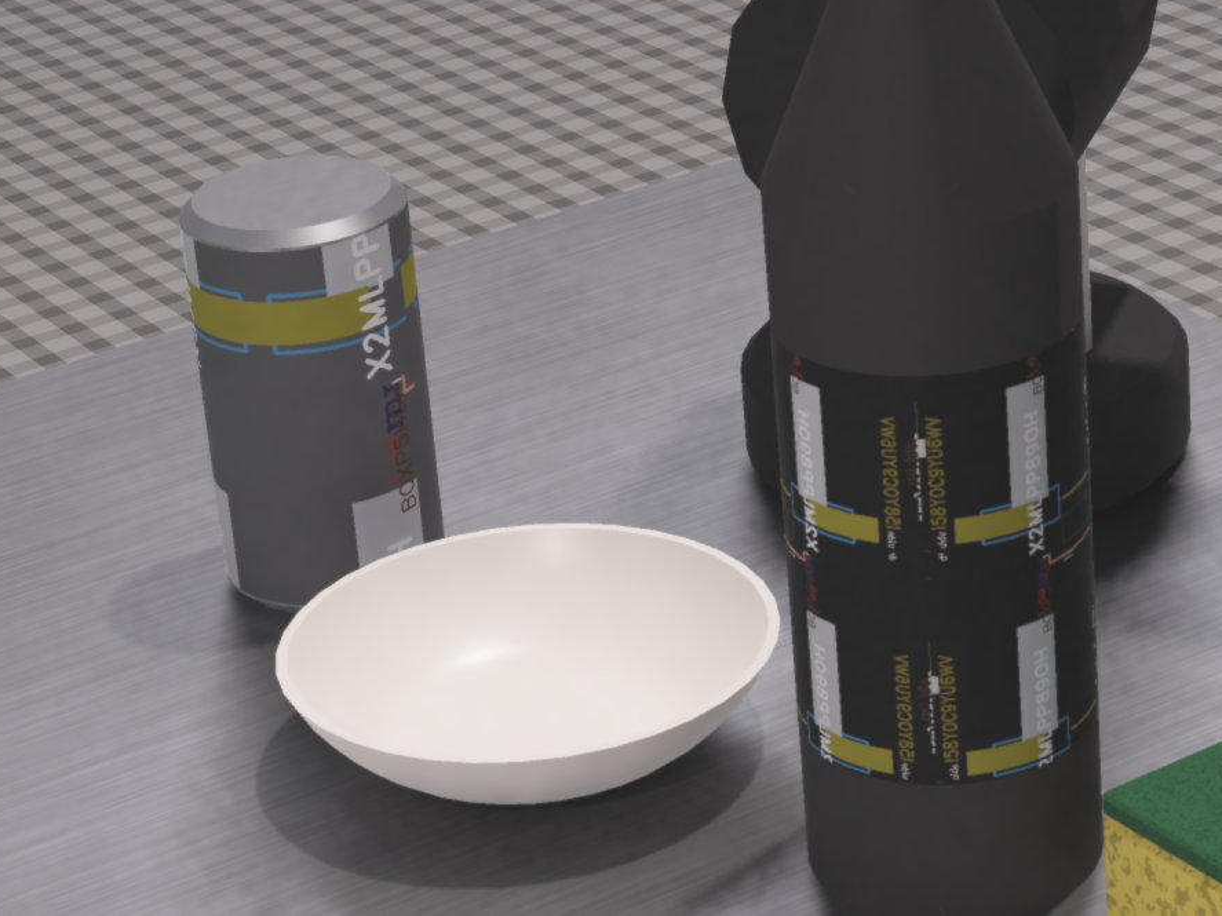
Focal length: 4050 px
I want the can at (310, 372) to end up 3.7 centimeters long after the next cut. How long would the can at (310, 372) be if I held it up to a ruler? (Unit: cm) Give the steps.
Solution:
Distance: about 118.3 cm
Edge pixels: (286, 157), (342, 577)
Span in the image = sqrt((342 - 286)^2 + (577 - 157)^2) = 424 px
True span = distance * span in the image / focal length = 118.3 * 424 / 4050 = 12.4 cm
